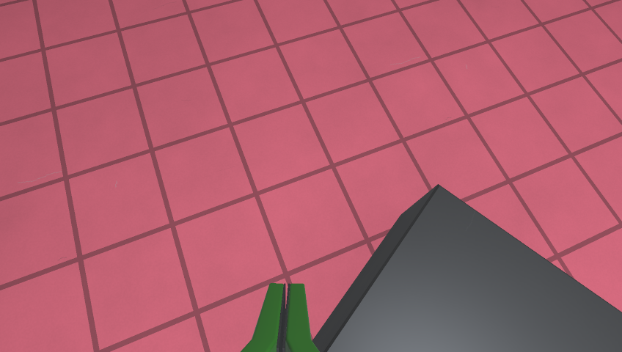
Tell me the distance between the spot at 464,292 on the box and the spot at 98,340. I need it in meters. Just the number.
0.155

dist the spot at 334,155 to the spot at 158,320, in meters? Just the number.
0.118

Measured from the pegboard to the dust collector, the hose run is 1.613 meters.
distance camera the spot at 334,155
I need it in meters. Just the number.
0.187

